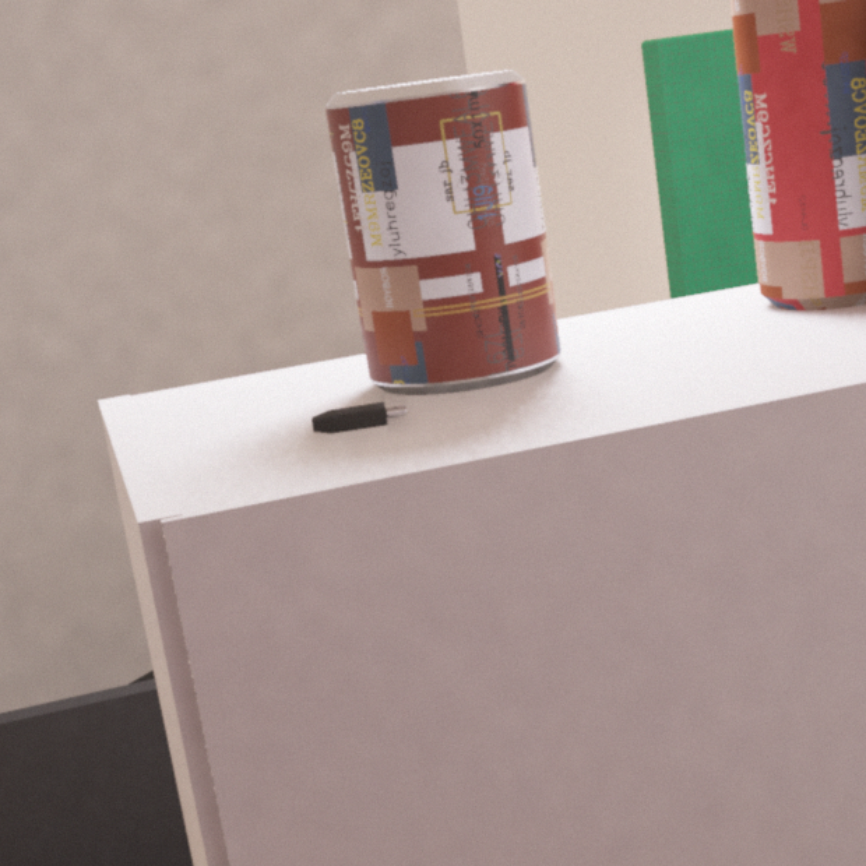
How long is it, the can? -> 109 mm
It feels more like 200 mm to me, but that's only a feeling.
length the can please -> 109 mm
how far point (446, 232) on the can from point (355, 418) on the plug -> 77 mm
